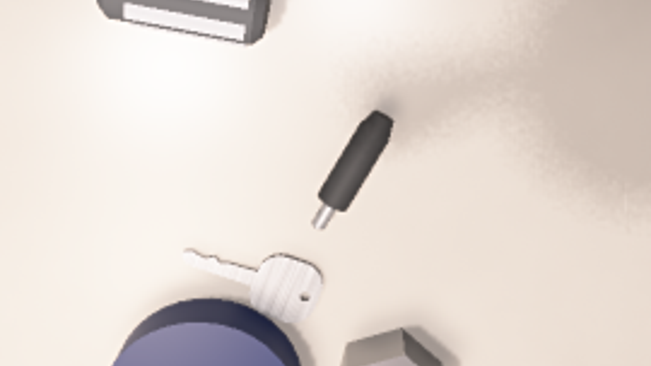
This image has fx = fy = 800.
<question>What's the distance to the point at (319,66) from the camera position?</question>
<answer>Around 282 mm</answer>
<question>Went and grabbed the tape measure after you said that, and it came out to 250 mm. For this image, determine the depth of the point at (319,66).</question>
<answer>250 mm</answer>
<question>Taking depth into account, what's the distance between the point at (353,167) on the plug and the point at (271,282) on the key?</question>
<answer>Around 51 mm</answer>
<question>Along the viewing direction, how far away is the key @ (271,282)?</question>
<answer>Around 271 mm</answer>
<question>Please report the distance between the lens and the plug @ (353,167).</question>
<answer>Around 249 mm</answer>
